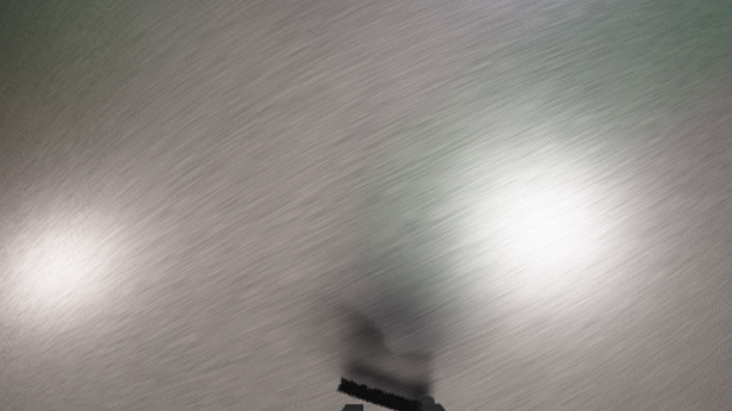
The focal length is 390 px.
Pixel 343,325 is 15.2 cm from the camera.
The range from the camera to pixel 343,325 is 15.2 cm.
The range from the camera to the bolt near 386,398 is 14.4 cm.
